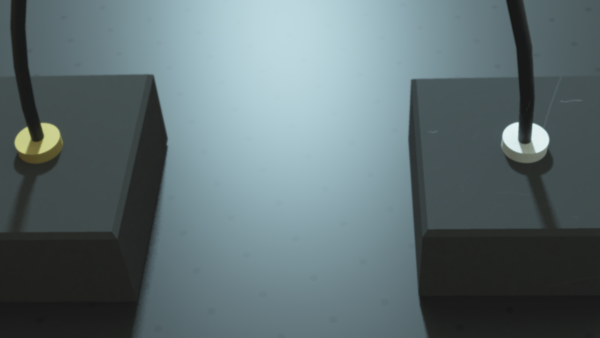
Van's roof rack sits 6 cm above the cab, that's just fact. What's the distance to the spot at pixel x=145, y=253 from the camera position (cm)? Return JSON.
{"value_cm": 37.5}
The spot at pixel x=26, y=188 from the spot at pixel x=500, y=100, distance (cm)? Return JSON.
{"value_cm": 19.2}
